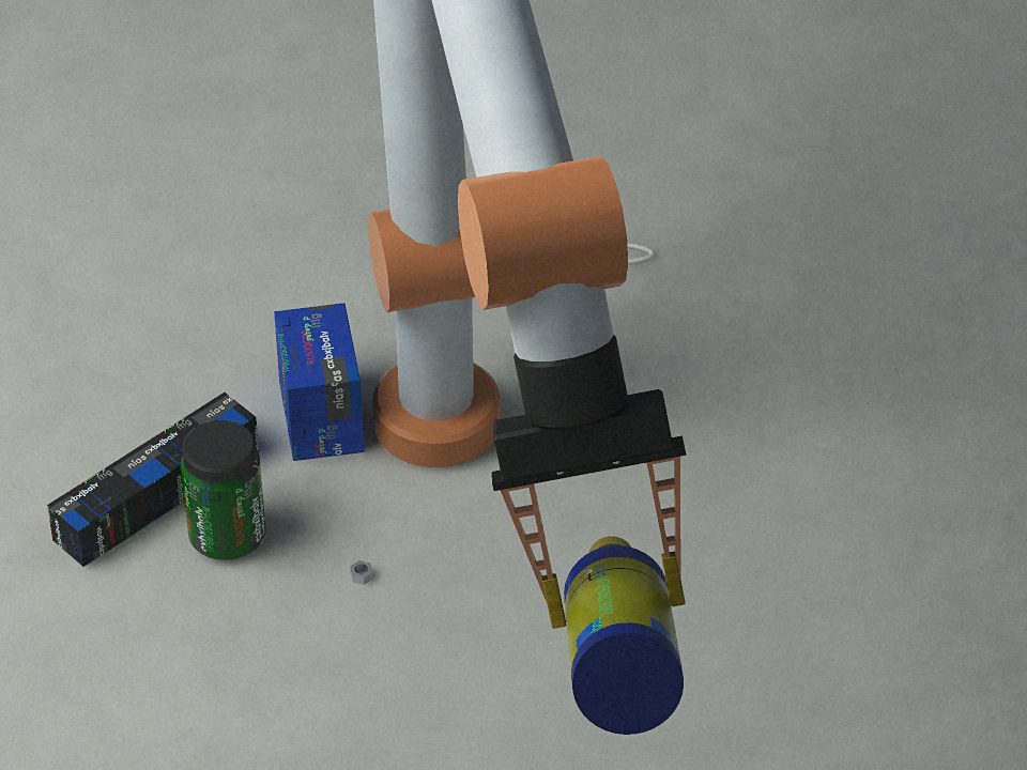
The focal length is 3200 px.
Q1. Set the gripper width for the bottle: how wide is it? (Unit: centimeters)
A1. 6 cm

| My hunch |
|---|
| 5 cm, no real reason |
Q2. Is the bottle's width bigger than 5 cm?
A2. yes

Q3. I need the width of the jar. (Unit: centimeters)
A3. 6 cm

